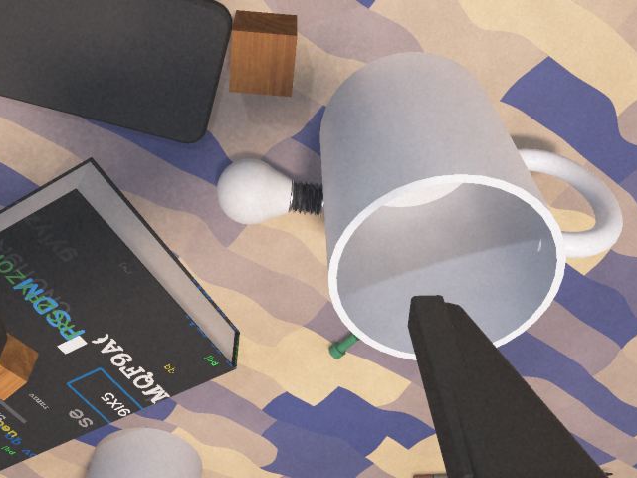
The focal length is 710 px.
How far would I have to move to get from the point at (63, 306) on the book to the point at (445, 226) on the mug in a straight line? ~0.202m
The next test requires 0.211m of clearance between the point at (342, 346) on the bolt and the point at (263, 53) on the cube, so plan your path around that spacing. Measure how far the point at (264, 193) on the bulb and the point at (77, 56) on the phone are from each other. ~0.105m
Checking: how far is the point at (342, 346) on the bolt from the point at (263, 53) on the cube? ~0.193m
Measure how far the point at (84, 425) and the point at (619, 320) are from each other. ~0.325m
